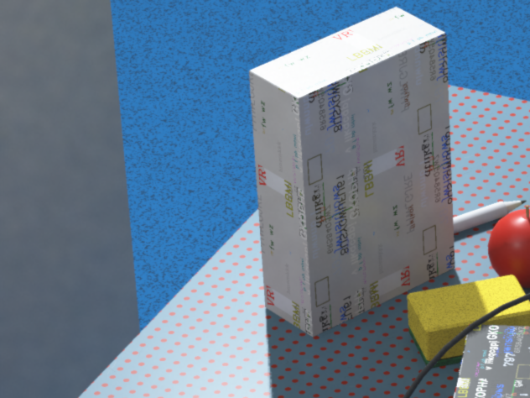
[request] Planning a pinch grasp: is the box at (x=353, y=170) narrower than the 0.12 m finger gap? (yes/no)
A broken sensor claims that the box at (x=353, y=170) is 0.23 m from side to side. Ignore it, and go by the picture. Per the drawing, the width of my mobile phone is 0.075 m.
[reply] No.
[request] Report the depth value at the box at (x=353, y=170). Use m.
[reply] 3.13 m.
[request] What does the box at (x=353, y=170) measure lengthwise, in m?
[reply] 0.23 m.
